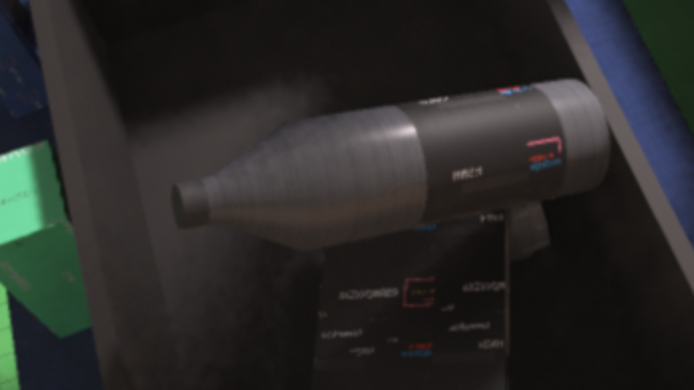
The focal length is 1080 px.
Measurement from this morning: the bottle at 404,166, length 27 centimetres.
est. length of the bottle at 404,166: 27 centimetres
